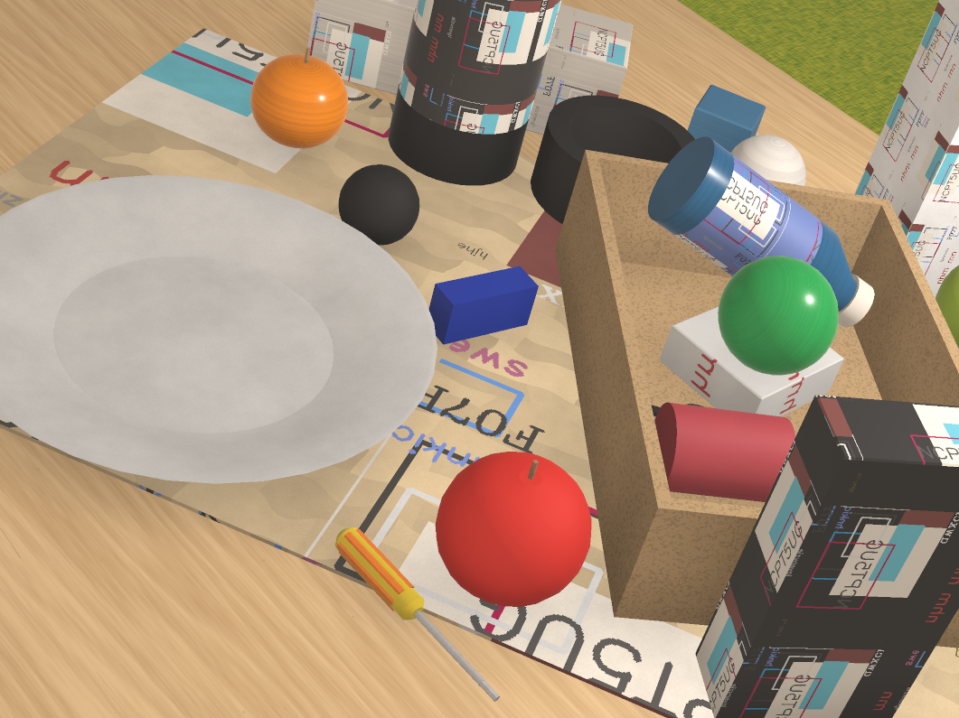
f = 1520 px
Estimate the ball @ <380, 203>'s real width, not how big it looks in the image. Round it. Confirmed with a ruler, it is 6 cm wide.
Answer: 6 cm
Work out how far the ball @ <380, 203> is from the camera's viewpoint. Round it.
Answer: around 114 cm
